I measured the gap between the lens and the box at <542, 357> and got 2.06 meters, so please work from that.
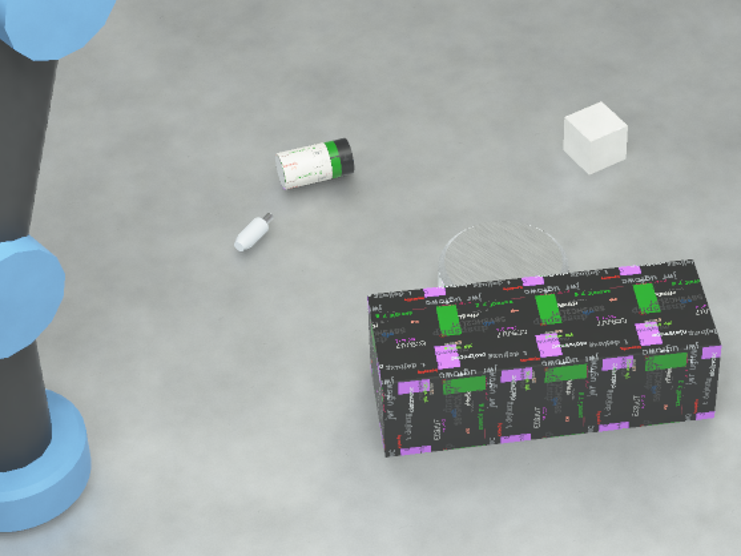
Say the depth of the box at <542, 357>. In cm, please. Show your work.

Distance from the camera ≈ 206.0 cm (given)
There's nothing to calculate: the depth is 206.0 cm.
